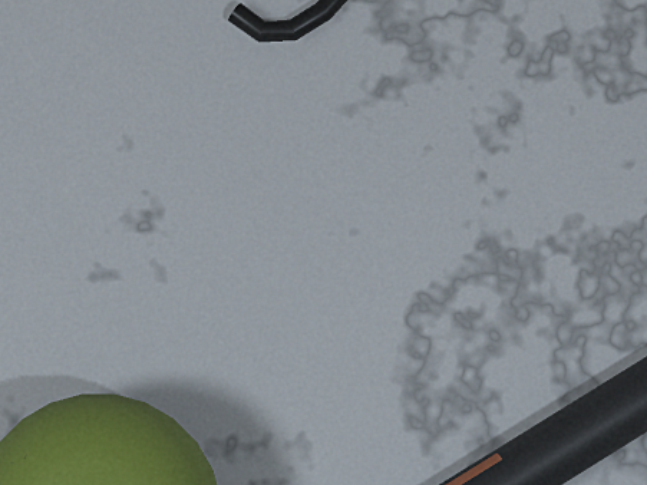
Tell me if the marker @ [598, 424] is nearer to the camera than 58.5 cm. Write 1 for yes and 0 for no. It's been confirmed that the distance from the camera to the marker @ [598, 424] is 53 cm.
1
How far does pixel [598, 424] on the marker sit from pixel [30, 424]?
13.4 cm
